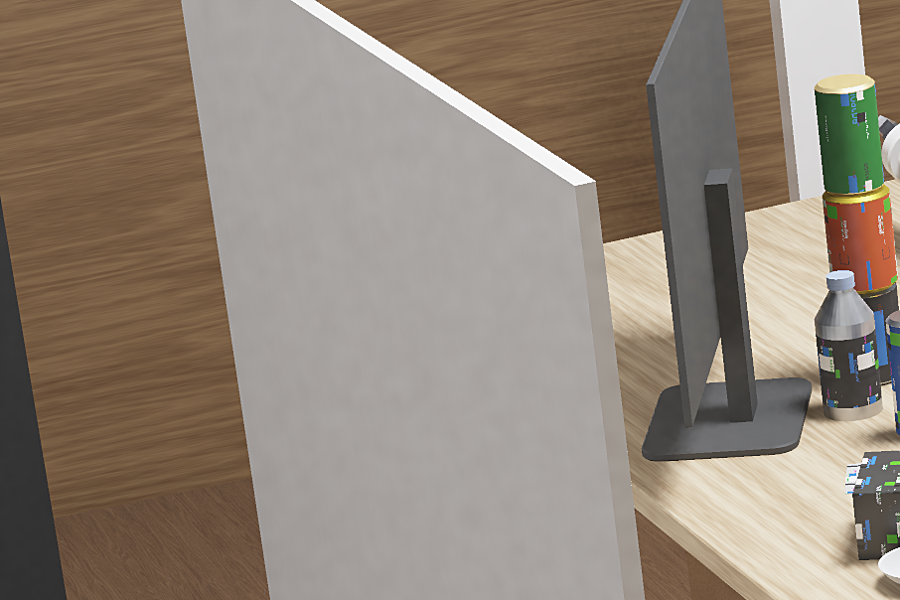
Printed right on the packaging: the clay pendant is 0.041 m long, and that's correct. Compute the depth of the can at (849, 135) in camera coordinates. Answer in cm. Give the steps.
Real span ≈ 13.2 cm
Opposite edges: (843, 74), (855, 196)
Span in pixels = √((855 - 843)² + (196 - 74)²) = 123 px
Focal length ≈ 4250 px
Distance = focal length · real span / span in pixels = 4250 · 13.2 / 123 = 456.1 cm
